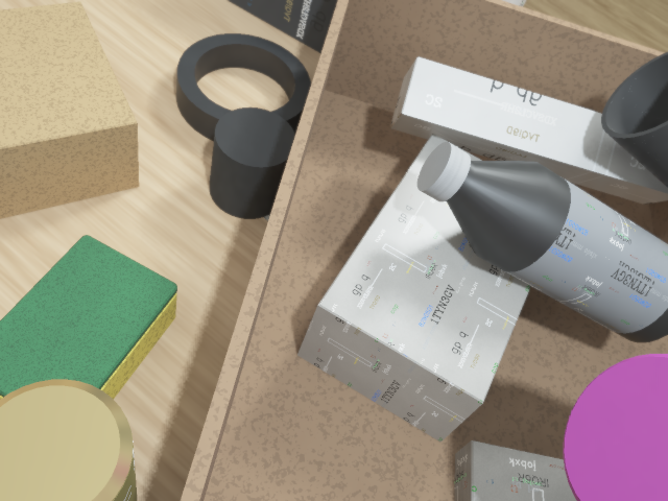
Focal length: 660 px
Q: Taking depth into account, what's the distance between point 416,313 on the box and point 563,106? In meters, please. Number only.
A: 0.178
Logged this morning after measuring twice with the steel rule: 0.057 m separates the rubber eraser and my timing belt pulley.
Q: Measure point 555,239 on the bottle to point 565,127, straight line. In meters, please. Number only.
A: 0.114
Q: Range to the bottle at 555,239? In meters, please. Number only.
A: 0.346
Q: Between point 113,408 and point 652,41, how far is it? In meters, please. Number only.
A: 2.276
